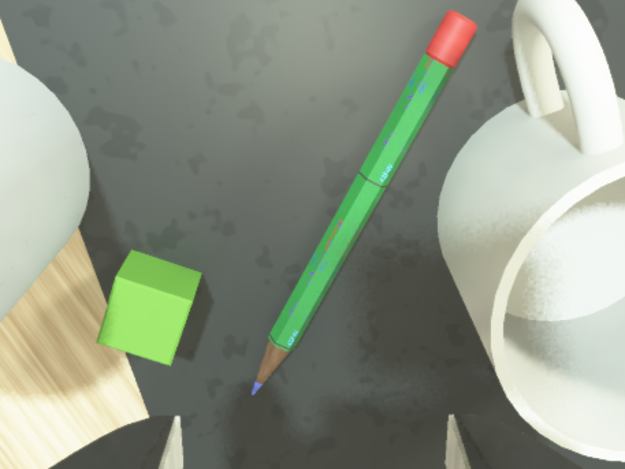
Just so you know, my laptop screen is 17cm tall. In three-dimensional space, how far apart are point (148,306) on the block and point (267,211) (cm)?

Just about 4.9cm.

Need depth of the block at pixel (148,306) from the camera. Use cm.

Depth: 23.6cm.

